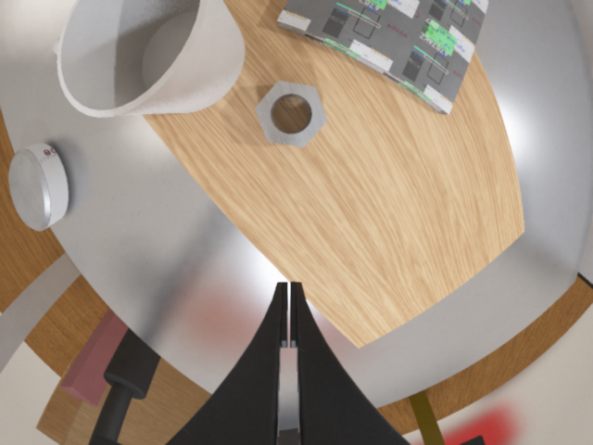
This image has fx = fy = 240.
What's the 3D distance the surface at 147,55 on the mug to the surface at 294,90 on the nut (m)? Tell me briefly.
~0.115 meters
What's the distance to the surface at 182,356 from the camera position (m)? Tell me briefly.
About 0.262 meters.
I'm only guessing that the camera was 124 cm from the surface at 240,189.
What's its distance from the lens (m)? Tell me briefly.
Around 0.175 meters.
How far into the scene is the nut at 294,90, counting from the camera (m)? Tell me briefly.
Somewhere near 0.13 meters.
